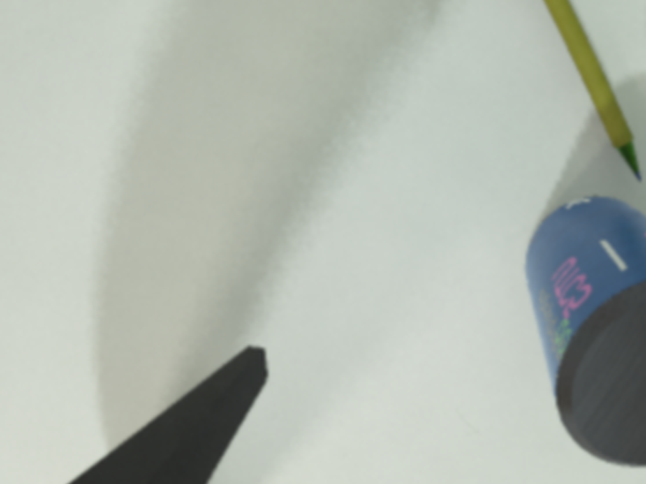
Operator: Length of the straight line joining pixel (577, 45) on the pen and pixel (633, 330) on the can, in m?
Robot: 0.139
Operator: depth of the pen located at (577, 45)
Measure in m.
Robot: 0.218
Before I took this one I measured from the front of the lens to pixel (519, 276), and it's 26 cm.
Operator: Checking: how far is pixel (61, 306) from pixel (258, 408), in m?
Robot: 0.136
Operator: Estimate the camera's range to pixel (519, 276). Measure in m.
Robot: 0.26
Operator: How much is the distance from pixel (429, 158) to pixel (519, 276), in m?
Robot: 0.07
